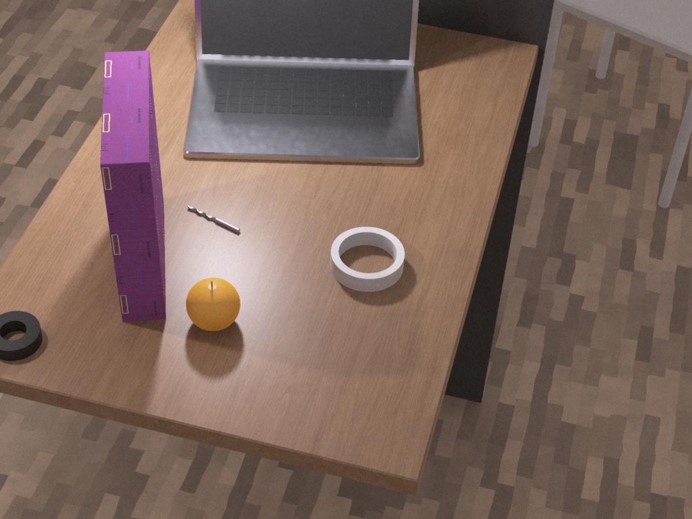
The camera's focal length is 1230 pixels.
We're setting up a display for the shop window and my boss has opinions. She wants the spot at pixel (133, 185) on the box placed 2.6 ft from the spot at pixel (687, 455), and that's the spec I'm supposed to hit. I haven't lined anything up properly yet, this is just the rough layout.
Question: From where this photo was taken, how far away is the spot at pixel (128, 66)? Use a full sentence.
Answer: Relative to the camera, the spot at pixel (128, 66) sits at a depth of 4.8 ft.

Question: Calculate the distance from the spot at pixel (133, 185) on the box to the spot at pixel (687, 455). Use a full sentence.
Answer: A string stretched from the spot at pixel (133, 185) on the box to the spot at pixel (687, 455) would measure 5.2 ft.

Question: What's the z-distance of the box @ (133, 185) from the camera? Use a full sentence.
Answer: The distance between the lens and the box @ (133, 185) is 4.5 ft.

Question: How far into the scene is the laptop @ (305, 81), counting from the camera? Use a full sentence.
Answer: The laptop @ (305, 81) has a depth from the camera of 6.1 ft.

